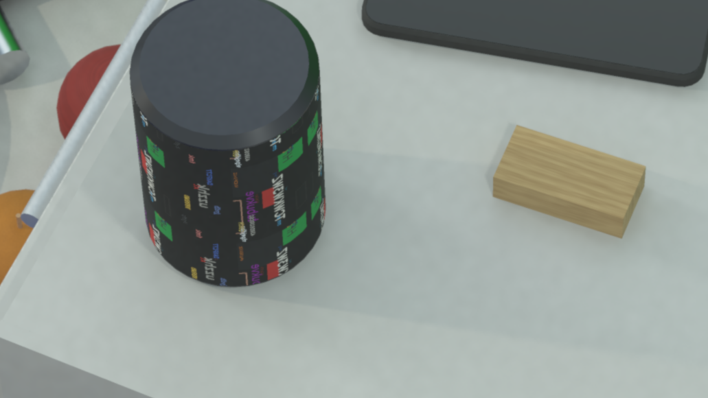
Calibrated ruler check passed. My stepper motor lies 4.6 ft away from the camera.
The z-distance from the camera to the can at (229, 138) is 5.2 ft.
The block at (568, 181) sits 5.5 ft from the camera.
